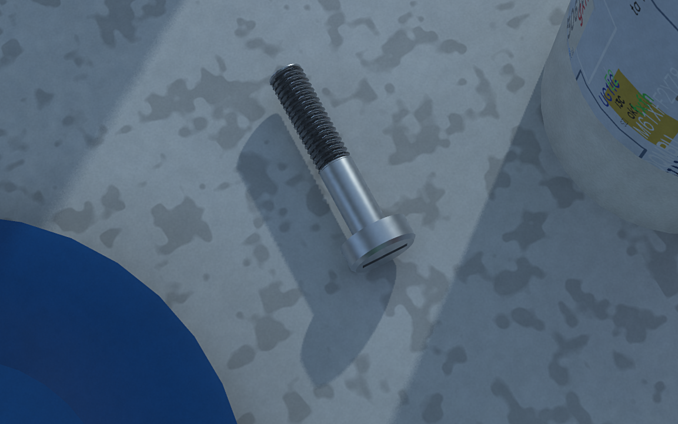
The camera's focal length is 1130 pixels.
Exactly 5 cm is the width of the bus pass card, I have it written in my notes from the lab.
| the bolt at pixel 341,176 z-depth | 29 cm |
